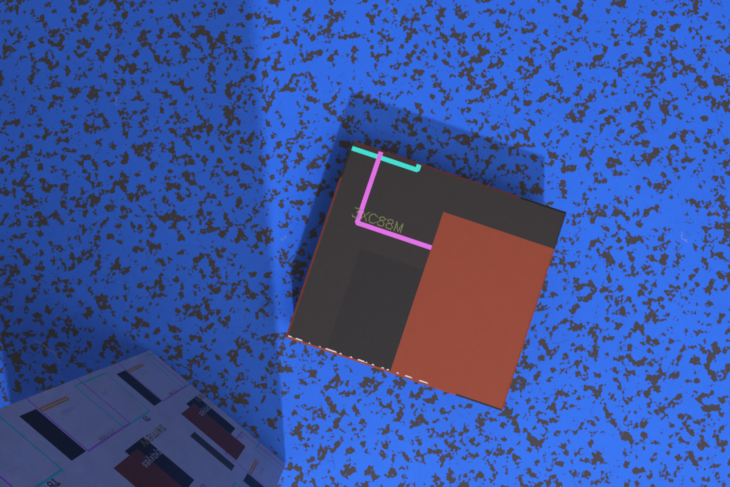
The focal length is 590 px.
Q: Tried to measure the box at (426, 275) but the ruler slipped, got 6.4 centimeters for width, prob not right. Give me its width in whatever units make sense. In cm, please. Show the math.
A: Distance from the camera ≈ 20.6 cm
Edge pixels: (318, 239), (534, 311)
Size in the image = √((534 − 318)² + (311 − 239)²) = 228 px
Actual size = distance from the camera × size in the image / focal length = 20.6 × 228 / 590 = 8.0 cm
